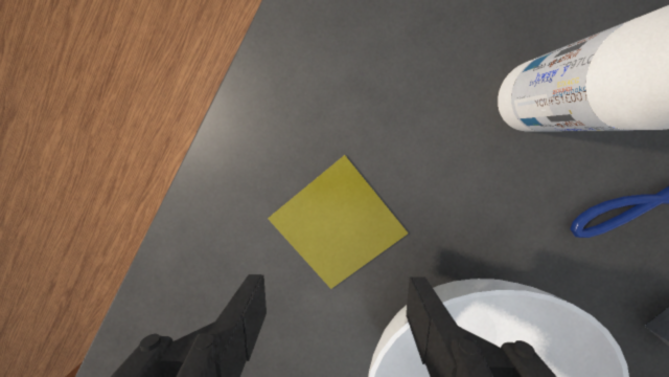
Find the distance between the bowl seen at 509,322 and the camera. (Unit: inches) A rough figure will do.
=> 8
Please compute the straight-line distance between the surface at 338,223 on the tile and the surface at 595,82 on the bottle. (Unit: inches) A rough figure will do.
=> 6
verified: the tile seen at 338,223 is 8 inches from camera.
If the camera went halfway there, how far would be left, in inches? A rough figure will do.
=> 4
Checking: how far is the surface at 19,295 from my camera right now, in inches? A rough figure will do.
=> 46
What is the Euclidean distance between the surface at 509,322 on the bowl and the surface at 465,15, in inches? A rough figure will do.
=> 9
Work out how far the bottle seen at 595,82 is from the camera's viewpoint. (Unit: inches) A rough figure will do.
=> 4
